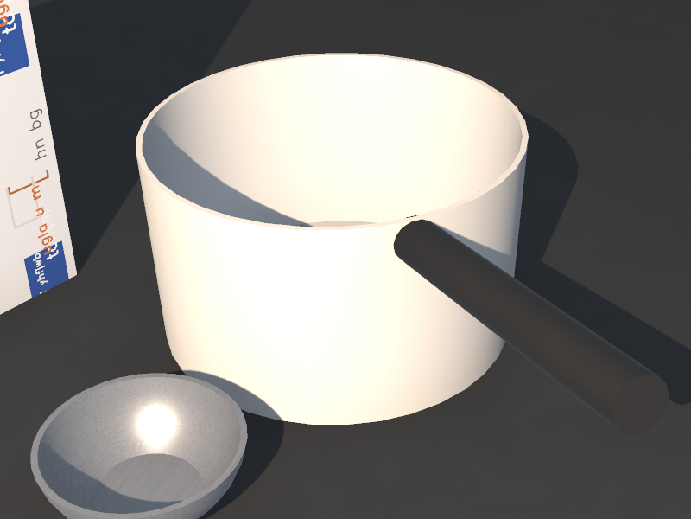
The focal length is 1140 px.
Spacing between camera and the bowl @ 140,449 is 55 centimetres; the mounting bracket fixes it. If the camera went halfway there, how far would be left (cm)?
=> 27.5
